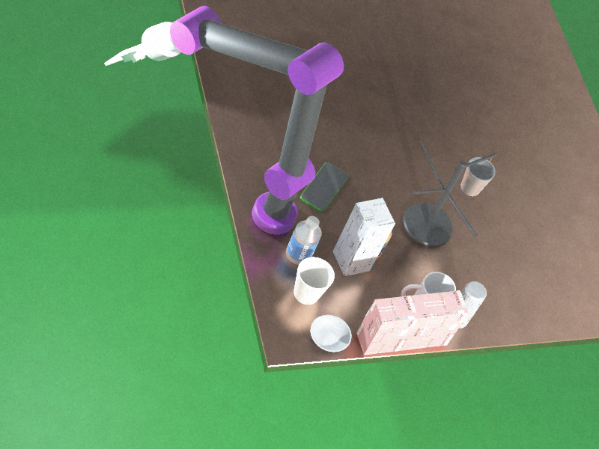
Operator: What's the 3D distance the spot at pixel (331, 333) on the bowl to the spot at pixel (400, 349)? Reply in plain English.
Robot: About 0.17 m.
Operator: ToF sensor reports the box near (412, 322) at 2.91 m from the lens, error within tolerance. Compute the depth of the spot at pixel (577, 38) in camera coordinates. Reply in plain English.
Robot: 5.07 m.
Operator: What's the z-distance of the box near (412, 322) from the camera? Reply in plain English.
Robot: The camera is 2.91 m from the box near (412, 322).
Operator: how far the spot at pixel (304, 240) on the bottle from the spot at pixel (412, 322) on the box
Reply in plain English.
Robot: It comes to 0.32 m.
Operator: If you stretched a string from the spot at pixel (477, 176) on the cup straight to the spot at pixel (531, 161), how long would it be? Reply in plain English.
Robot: 0.38 m
